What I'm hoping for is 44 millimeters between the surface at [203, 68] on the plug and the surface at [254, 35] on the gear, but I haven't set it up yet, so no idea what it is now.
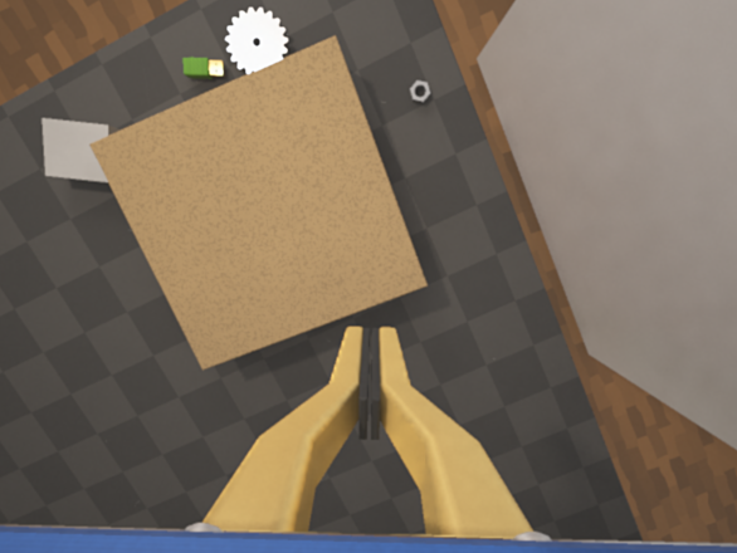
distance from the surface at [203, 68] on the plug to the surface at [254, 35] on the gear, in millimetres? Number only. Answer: 55
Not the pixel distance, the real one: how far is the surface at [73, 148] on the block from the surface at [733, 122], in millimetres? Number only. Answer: 702
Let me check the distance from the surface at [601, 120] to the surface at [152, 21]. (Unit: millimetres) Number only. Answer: 670
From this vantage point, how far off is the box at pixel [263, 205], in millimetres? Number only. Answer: 306
